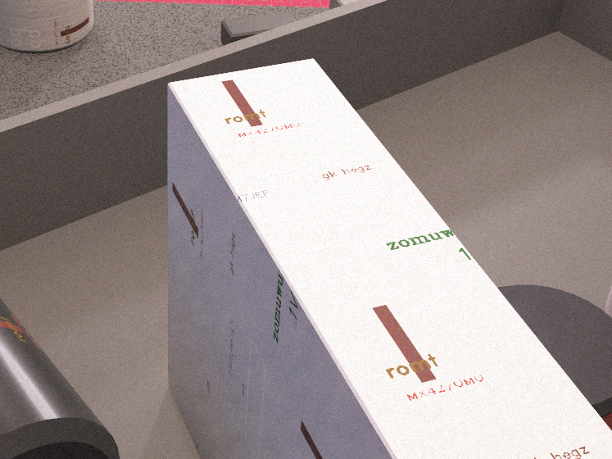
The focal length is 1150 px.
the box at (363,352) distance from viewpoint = 322 millimeters
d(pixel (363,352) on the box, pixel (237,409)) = 114 millimeters
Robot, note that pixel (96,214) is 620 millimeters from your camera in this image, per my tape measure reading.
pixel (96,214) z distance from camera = 620 millimeters
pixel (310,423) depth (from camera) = 349 millimeters
